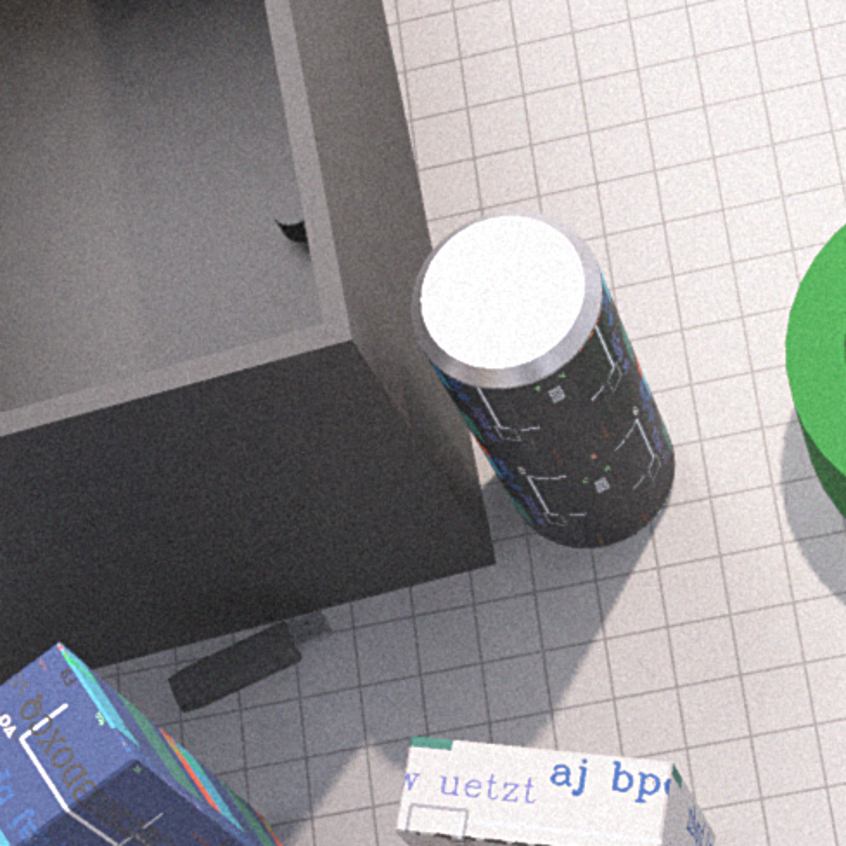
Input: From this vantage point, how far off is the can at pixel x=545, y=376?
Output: 715 mm
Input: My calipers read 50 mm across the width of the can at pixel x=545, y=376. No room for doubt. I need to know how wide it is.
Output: 50 mm
